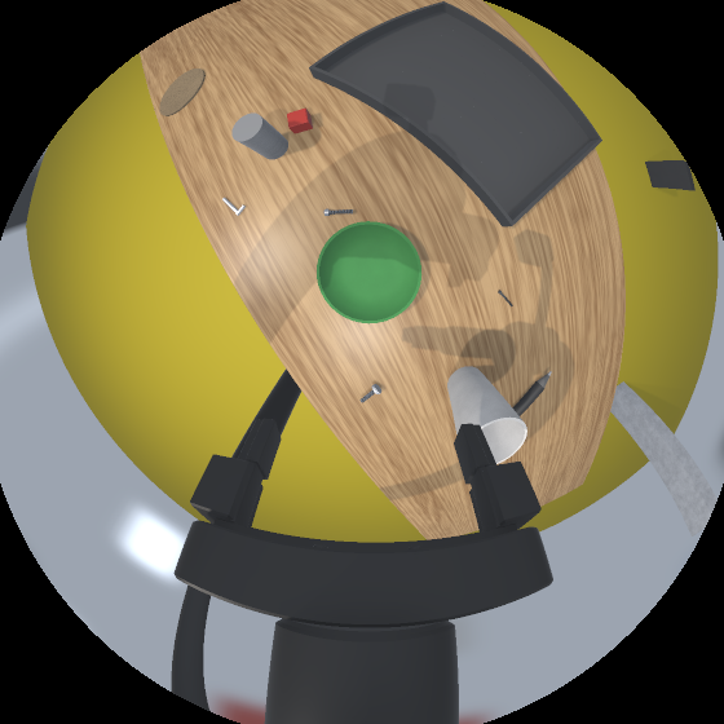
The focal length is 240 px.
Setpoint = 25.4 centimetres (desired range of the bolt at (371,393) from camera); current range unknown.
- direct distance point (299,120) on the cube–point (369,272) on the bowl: 18.8 centimetres
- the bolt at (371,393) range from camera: 30.4 centimetres
